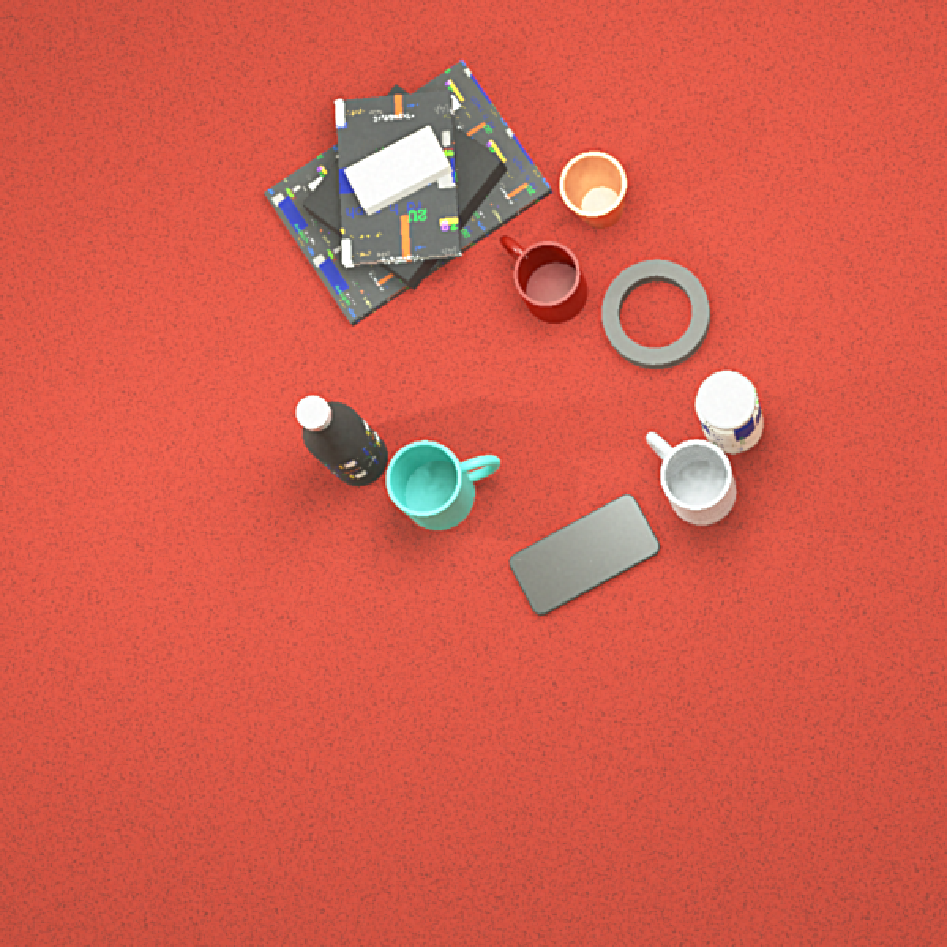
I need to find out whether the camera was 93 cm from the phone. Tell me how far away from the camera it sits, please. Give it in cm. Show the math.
Real span ≈ 14.2 cm
Endpoints: (522, 588), (646, 521)
Span in the image = sqrt((646 - 522)^2 + (588 - 521)^2) = 141 px
Focal length ≈ 2670 px
Distance = focal length * real span / span in the image = 2670 * 14.2 / 141 = 268.9 cm
